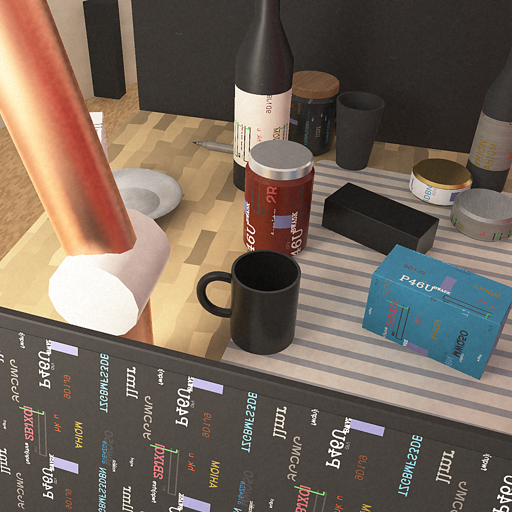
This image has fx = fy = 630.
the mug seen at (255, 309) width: 10.6cm
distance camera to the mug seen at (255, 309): 61cm
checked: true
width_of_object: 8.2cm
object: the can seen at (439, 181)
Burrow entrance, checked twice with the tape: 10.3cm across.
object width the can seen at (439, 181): 8.2cm
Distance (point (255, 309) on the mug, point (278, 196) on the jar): 16.1cm
